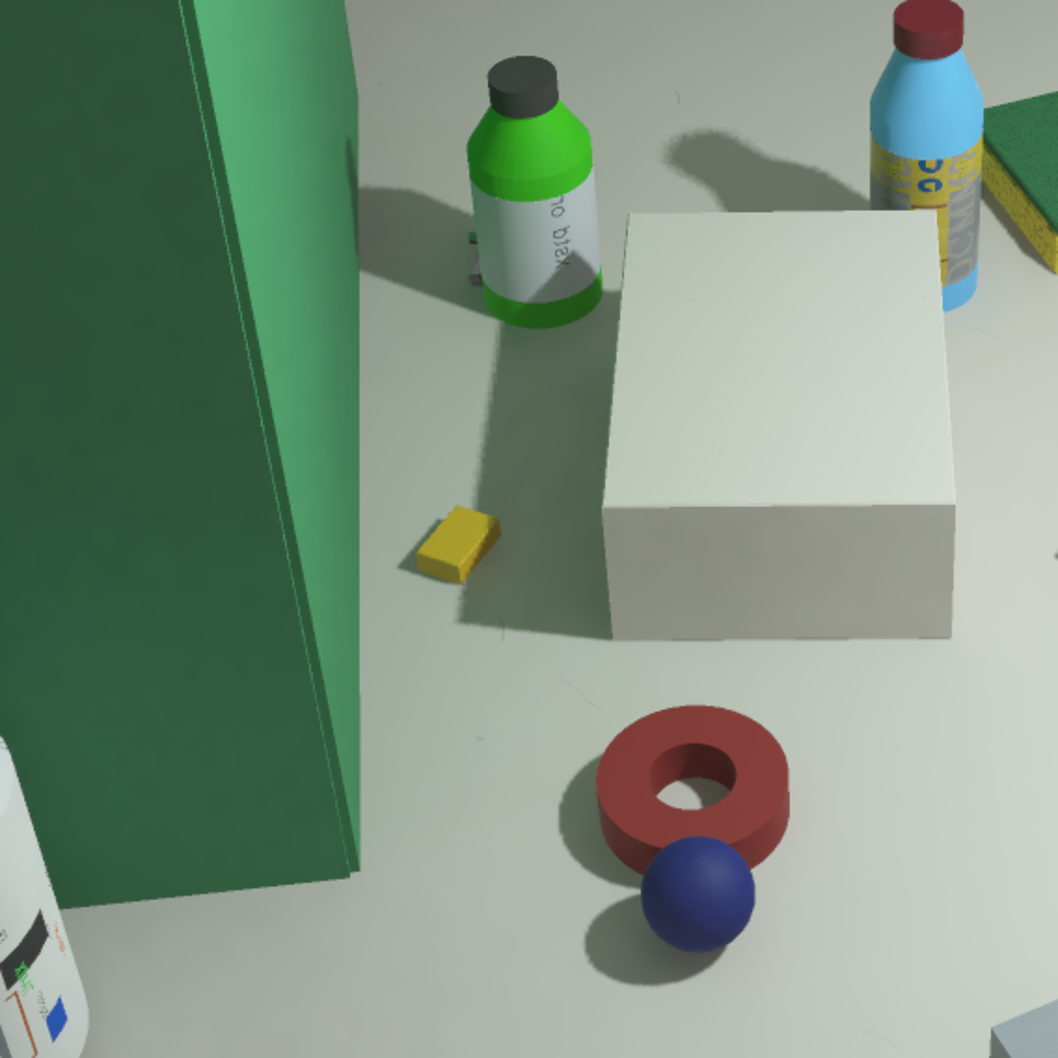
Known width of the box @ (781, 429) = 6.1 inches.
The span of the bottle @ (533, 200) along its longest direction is 5.8 inches.
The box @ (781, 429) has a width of 6.1 inches.
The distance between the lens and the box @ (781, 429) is 46.3 inches.
